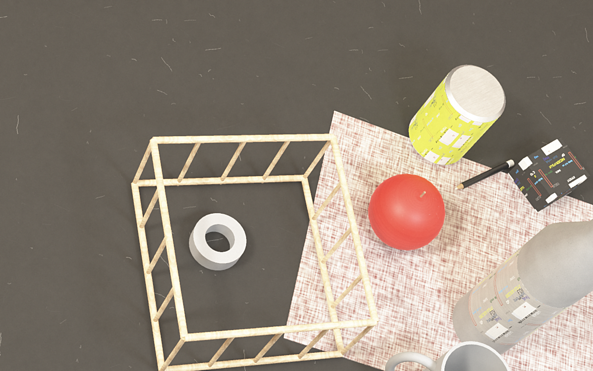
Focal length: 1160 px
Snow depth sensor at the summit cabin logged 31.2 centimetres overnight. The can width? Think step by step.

Depth ≈ 129.6 cm
Endpoints: (432, 93), (480, 137)
Apparent size = √((480 - 432)² + (137 - 93)²) = 65 px
Physical size = depth · apparent size / focal length = 129.6 · 65 / 1160 = 7.3 cm
